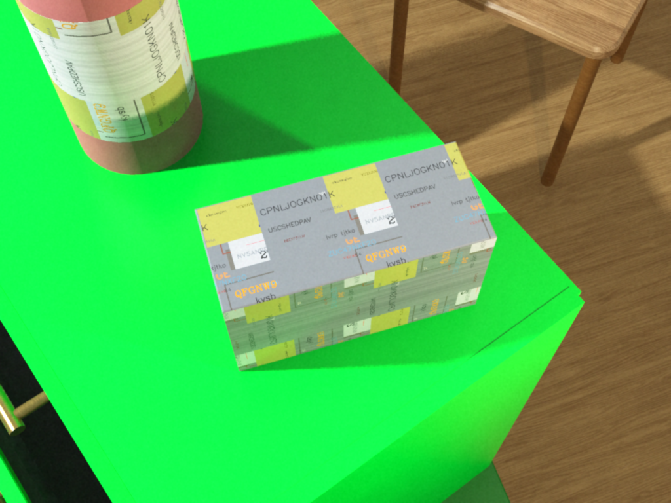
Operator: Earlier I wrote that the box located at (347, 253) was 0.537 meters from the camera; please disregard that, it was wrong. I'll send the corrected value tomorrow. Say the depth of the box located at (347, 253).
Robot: That's 0.506 meters.
